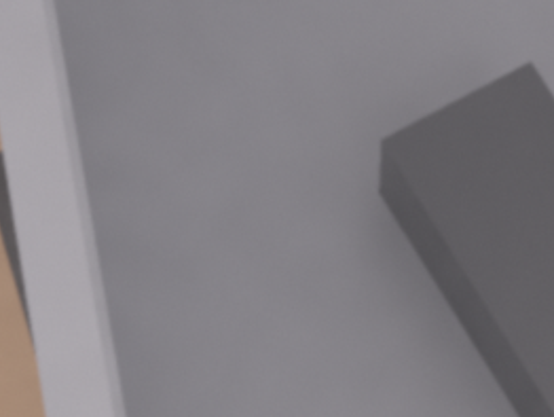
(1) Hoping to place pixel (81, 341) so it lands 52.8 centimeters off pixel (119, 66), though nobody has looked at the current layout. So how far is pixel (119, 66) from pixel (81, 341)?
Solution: From pixel (119, 66) to pixel (81, 341) it is 14.4 centimeters.
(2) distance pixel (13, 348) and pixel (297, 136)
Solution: Measured in 3D, the distance from pixel (13, 348) to pixel (297, 136) is 13.2 centimeters.
